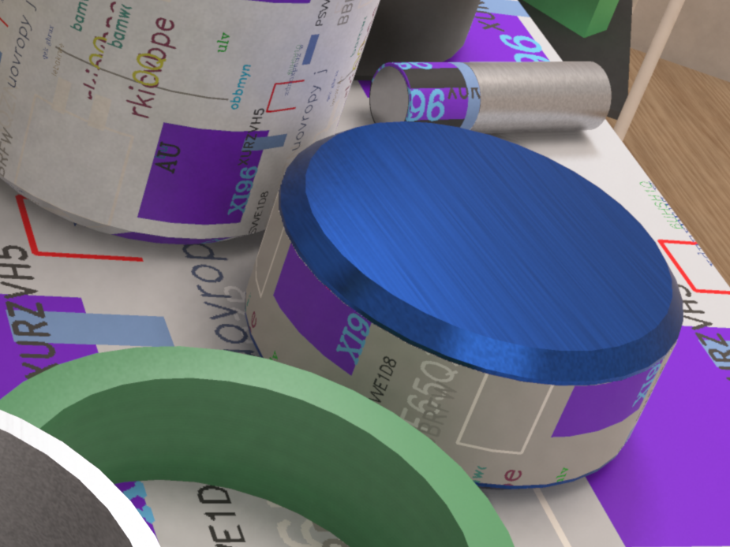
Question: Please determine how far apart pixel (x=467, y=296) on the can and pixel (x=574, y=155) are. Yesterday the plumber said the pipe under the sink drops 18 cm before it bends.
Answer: around 14.6 cm

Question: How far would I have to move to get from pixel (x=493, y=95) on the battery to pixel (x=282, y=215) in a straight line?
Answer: around 12.1 cm

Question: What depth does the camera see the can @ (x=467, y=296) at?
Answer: around 34.3 cm

